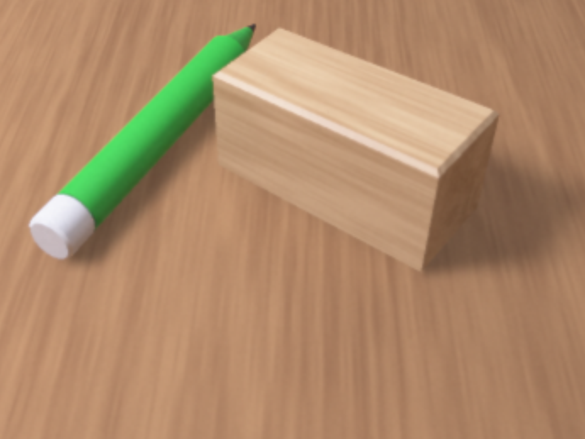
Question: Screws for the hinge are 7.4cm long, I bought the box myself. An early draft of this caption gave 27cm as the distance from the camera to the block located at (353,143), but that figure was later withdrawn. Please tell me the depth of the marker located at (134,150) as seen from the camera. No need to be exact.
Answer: 23cm.

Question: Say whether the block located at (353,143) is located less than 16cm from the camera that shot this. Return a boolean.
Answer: False

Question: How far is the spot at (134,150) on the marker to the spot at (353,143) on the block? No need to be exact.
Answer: 7cm.

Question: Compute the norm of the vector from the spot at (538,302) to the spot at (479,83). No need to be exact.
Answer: 9cm.

